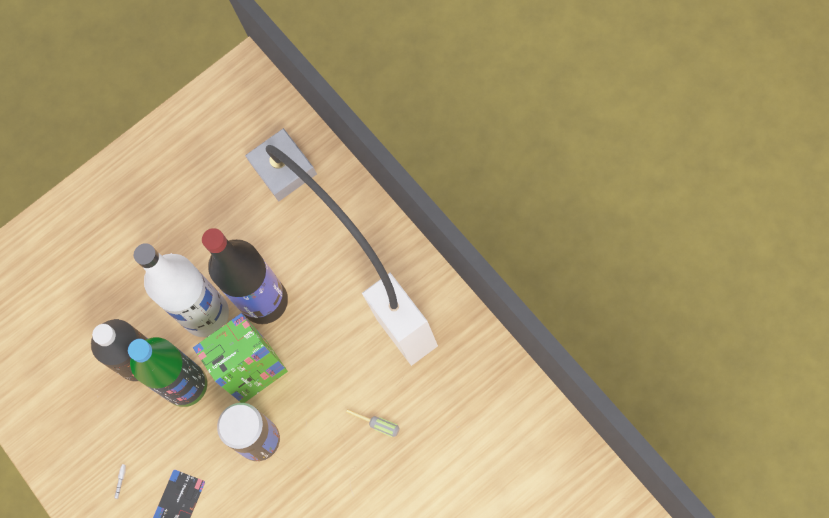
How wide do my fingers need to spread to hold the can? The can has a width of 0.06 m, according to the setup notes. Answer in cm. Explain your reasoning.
Actual span: about 6.0 cm (your figure)
Answer: 6.0 cm
